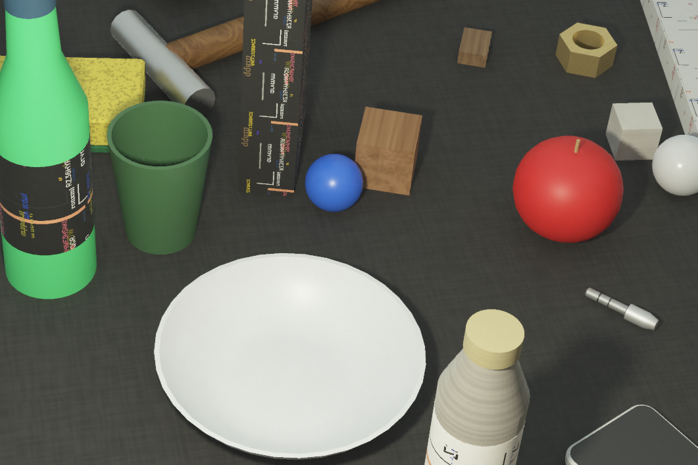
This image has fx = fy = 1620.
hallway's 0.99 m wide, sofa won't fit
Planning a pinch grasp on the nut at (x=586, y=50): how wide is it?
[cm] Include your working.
Depth ≈ 124.1 cm
Edges: (558, 44), (615, 55)
Size in pixels = √((615 − 558)² + (55 − 44)²) = 58 px
True size = depth × size in pixels / focal length = 124.1 × 58 / 1620 = 4.4 cm
